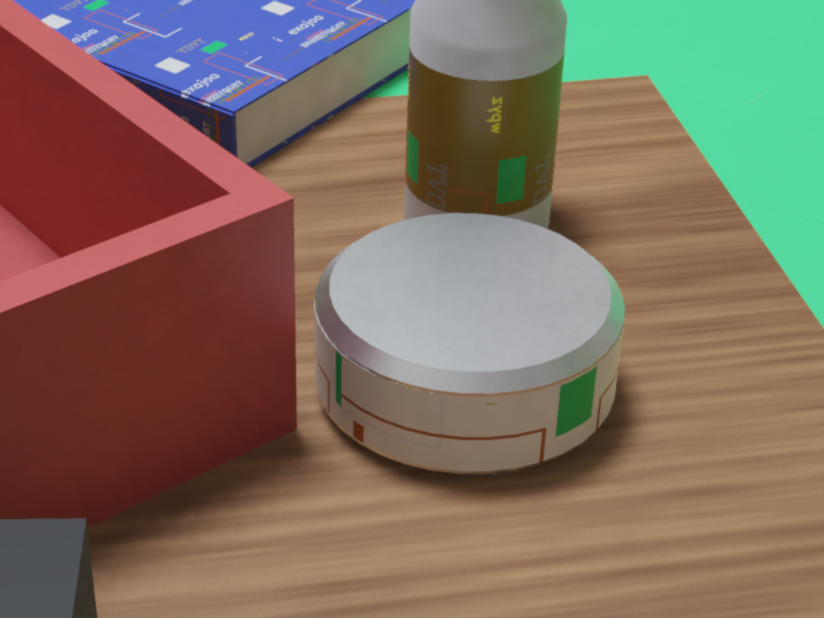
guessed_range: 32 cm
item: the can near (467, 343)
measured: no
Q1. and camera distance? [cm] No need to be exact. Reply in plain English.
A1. The camera is 44 cm from the can near (467, 343).

